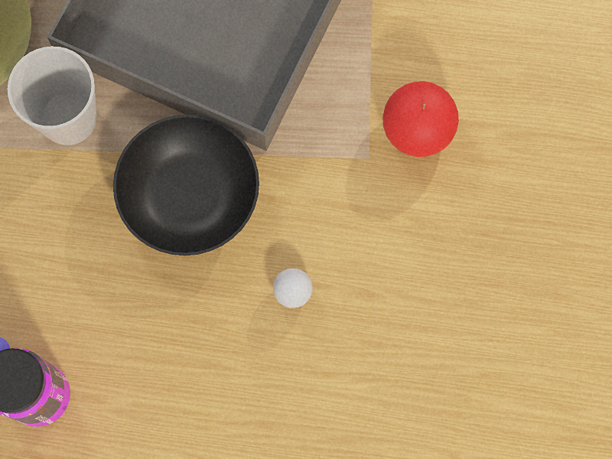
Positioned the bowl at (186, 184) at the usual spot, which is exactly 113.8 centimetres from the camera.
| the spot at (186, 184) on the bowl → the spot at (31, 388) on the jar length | 23.9 centimetres |
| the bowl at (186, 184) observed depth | 113.8 centimetres |
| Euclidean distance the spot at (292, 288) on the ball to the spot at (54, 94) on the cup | 27.6 centimetres |
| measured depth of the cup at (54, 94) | 115.3 centimetres |
